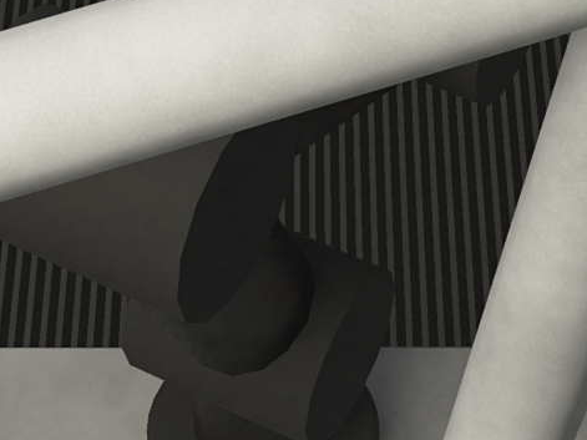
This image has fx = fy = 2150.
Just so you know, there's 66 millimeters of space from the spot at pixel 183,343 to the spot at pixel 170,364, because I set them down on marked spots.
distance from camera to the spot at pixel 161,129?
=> 526 millimeters
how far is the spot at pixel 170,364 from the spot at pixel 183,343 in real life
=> 66 millimeters
